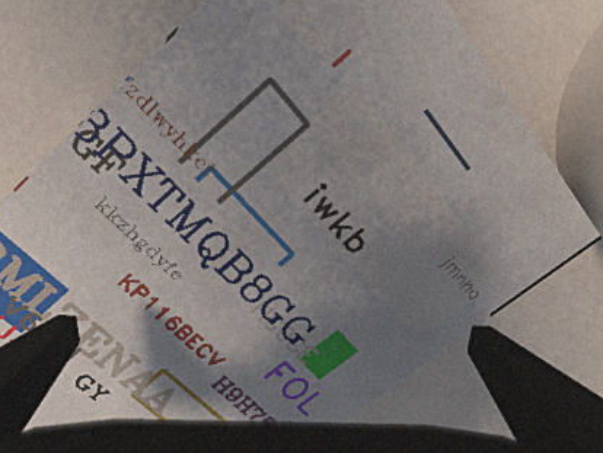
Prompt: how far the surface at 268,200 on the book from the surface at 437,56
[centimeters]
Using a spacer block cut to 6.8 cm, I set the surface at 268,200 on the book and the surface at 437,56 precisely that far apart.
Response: 6.8

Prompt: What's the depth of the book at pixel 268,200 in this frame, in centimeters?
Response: 13.7

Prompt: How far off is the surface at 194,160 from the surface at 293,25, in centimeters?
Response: 5

